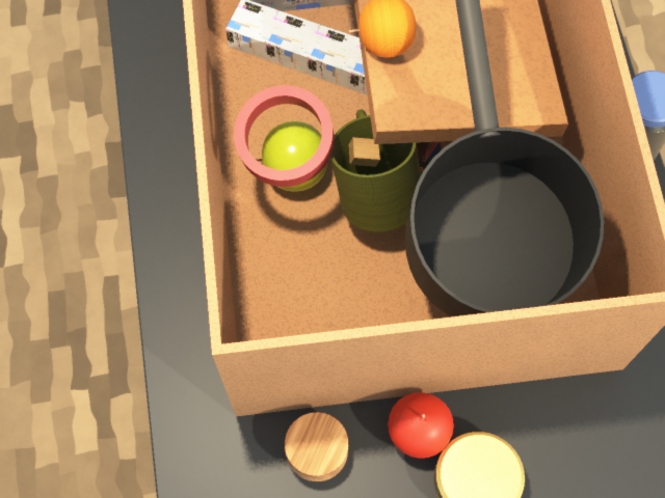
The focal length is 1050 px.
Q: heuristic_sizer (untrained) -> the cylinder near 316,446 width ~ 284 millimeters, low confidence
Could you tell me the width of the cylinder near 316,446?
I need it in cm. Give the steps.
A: Distance ≈ 101.4 cm
Edges: (285, 446), (347, 446)
Size in pixels = 347 - 285 = 62 px
Physical size = distance * size in pixels / focal length = 101.4 * 62 / 1050 = 6.0 cm
